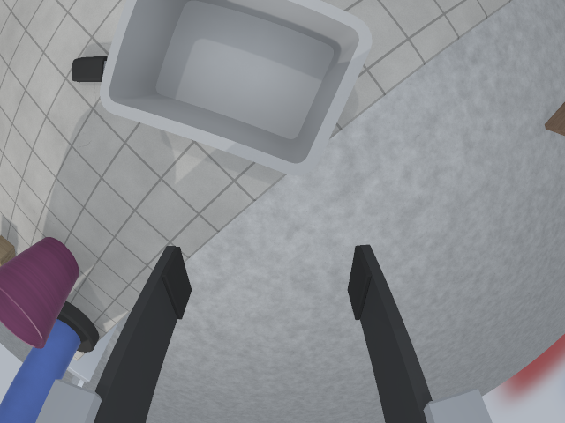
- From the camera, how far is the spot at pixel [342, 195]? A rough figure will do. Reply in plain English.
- The camera is separated from the spot at pixel [342, 195] by 107cm.
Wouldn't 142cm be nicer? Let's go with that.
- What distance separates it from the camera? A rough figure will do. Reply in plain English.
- The spot at pixel [342, 195] has a depth from the camera of 107cm.
